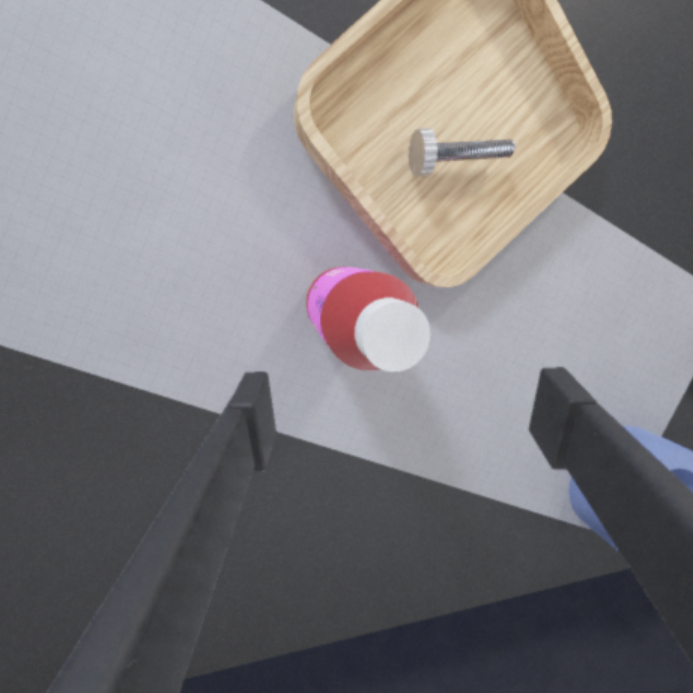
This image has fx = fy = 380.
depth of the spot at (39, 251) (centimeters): 22
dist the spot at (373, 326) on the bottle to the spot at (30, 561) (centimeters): 29
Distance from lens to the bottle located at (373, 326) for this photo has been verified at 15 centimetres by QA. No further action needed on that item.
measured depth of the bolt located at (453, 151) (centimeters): 23
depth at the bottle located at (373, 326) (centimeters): 15
